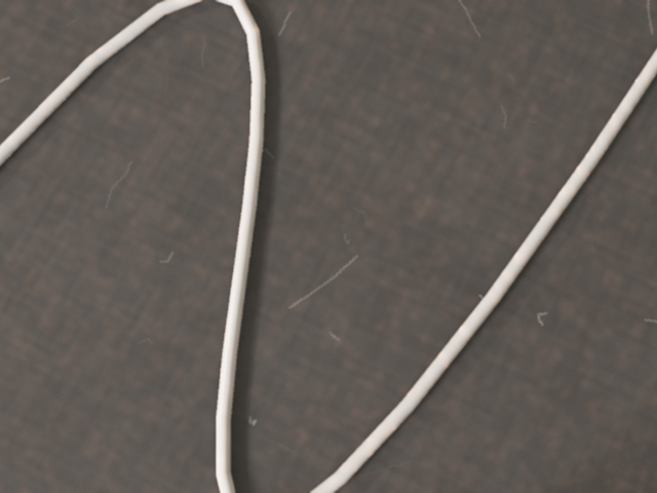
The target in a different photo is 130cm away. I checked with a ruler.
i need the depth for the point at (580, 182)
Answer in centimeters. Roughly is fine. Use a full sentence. The camera depth at the point at (580, 182) is 46cm.
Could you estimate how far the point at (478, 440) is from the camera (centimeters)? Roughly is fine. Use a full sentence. Seen from the camera, the point at (478, 440) lies at a depth of 44cm.
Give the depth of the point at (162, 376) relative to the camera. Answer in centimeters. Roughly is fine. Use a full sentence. Seen from the camera, the point at (162, 376) lies at a depth of 44cm.
